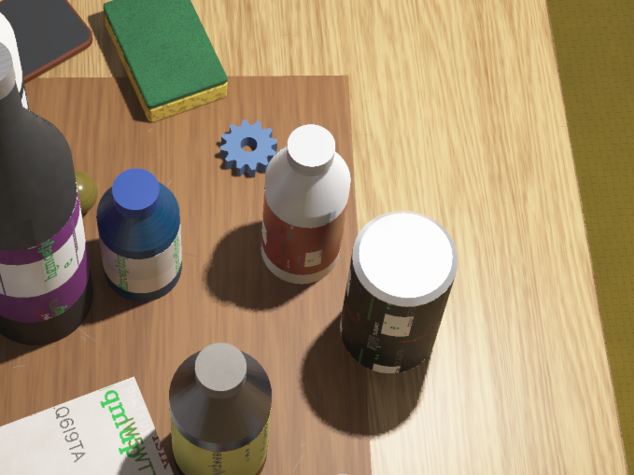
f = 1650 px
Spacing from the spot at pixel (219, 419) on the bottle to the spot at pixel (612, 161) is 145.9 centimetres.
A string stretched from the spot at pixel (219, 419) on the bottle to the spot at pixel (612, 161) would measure 145.9 centimetres.
